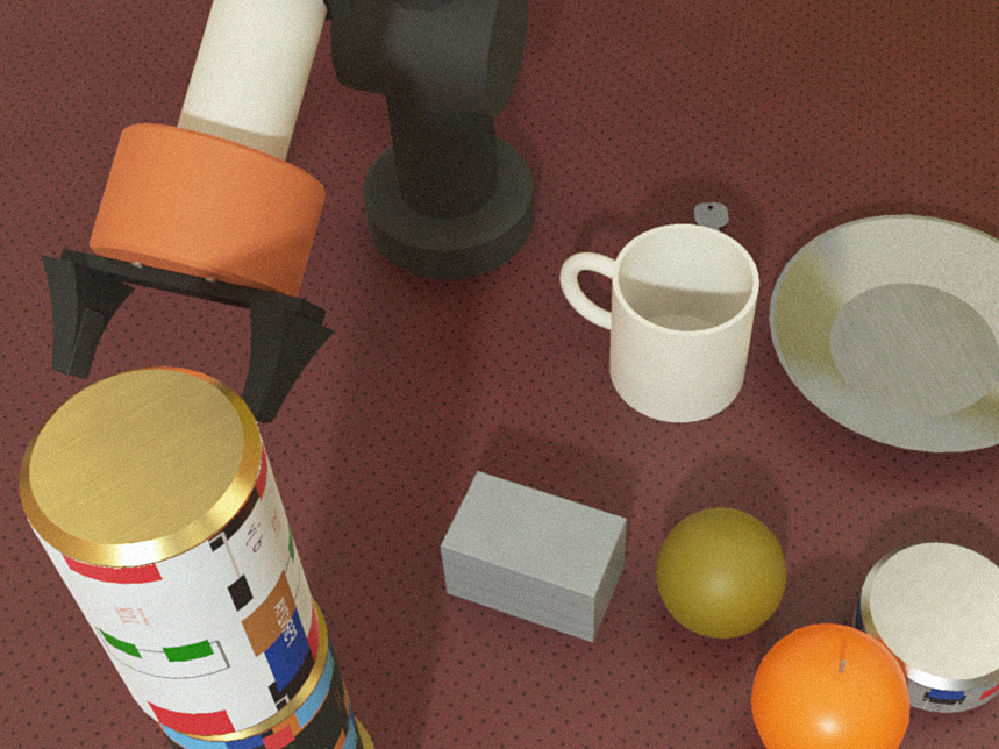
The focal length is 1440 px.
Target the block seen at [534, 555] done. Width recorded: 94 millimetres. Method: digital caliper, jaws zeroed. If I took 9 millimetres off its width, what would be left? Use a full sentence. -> That comes to 85 millimetres.
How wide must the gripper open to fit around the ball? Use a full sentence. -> The width across the ball works out to 67 millimetres.
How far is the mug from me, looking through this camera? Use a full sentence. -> The distance from the camera to the mug is 891 millimetres.
